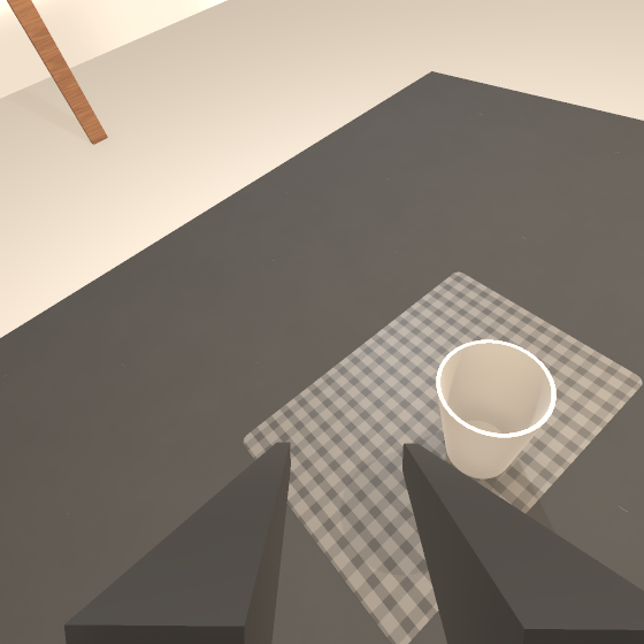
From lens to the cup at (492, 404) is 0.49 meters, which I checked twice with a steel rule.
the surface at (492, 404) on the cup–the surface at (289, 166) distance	0.685 meters
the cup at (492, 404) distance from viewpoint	0.49 meters
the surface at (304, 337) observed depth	0.649 meters
